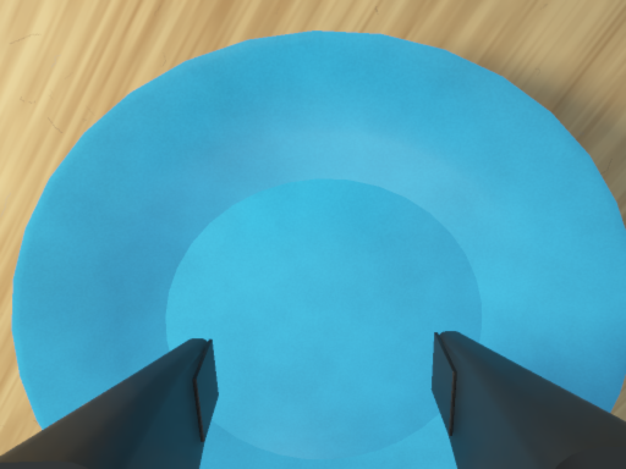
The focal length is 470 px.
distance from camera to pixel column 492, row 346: 18 centimetres
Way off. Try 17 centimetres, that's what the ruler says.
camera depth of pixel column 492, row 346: 17 centimetres
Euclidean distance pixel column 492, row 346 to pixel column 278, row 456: 9 centimetres
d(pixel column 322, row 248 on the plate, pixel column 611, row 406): 11 centimetres
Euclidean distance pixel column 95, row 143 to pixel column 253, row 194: 5 centimetres
